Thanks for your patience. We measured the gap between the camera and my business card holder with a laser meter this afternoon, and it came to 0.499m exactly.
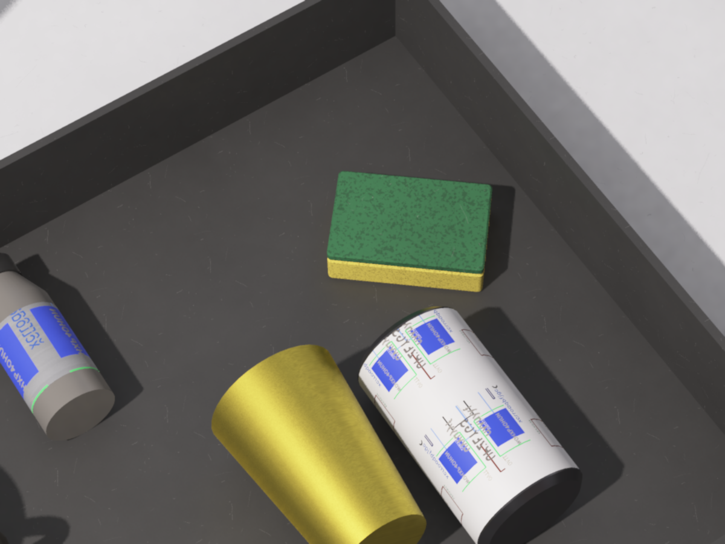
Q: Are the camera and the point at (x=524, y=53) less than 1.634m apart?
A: yep
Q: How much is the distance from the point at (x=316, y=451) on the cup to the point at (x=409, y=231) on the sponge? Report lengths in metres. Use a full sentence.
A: The point at (x=316, y=451) on the cup and the point at (x=409, y=231) on the sponge are 0.171m apart.
